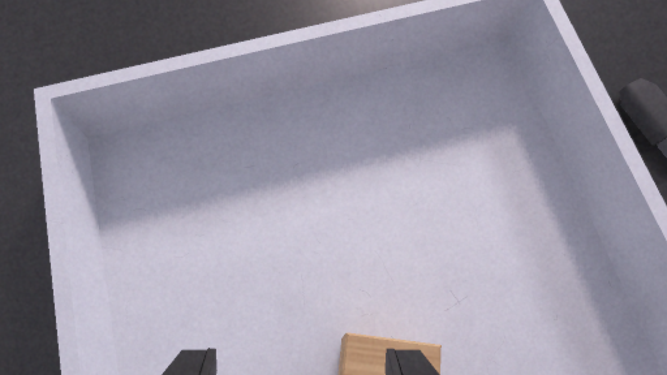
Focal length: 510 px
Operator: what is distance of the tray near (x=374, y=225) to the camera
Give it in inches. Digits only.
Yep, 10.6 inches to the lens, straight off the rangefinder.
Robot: 10.6
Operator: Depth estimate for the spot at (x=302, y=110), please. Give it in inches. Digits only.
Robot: 11.5
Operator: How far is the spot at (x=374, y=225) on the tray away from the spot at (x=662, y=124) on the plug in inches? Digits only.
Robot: 6.4
